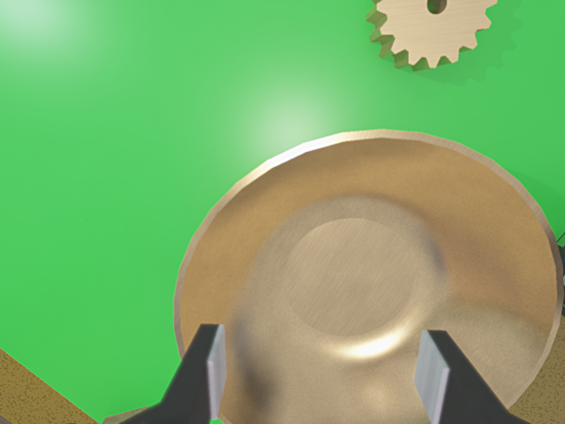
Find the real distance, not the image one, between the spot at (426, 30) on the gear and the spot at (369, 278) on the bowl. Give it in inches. 5 in
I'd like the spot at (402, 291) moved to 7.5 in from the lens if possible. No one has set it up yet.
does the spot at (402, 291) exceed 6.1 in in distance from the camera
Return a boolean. True
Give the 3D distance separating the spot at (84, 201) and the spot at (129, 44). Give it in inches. 3.3 in
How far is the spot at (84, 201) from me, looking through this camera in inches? 7.6 in
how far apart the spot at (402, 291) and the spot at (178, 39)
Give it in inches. 7 in
